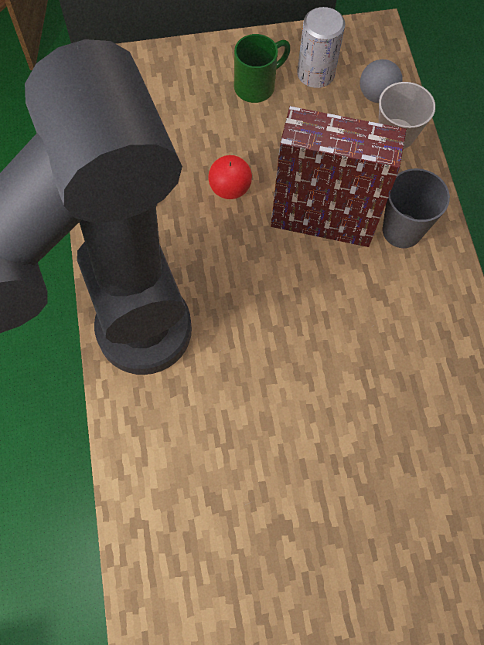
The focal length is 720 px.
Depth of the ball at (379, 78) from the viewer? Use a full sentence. Seen from the camera, the ball at (379, 78) lies at a depth of 117.5 cm.
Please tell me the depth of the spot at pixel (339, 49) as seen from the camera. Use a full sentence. The distance from the camera to the spot at pixel (339, 49) is 117.4 cm.
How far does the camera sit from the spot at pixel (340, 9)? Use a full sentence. Along the camera's viewing axis, the spot at pixel (340, 9) is 220.5 cm out.
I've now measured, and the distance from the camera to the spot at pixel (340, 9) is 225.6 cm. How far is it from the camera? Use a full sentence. The depth of the spot at pixel (340, 9) is 225.6 cm.
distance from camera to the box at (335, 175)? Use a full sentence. In camera coordinates, the box at (335, 175) has a depth of 99.7 cm.
